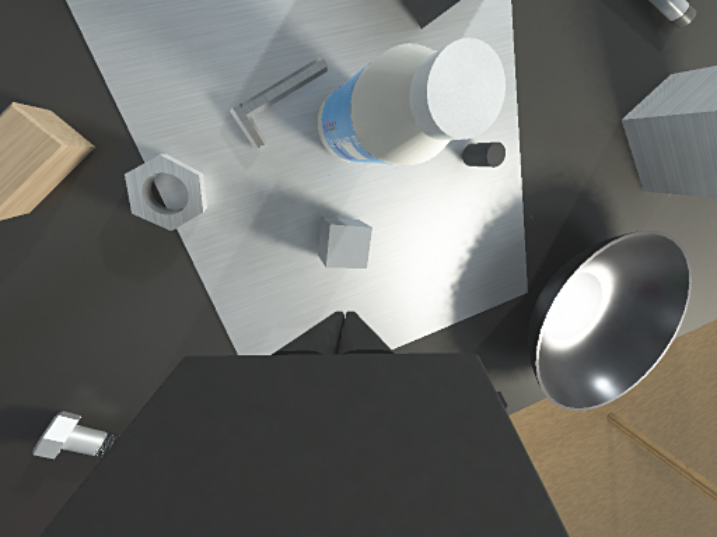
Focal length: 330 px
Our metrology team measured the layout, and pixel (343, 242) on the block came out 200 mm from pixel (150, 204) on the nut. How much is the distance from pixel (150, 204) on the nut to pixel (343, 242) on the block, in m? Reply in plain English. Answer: Using the given value, 0.2 m.
